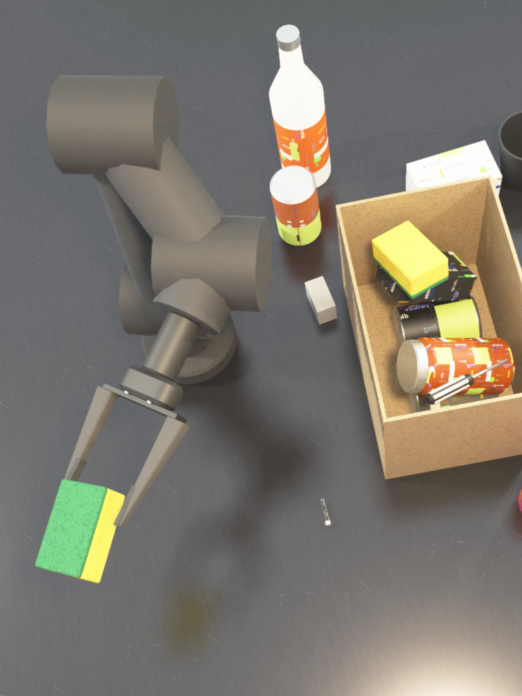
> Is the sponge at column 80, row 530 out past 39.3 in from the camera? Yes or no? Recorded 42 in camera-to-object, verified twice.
yes
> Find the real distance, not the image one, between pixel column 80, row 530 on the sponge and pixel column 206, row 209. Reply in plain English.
It comes to 15.5 in.
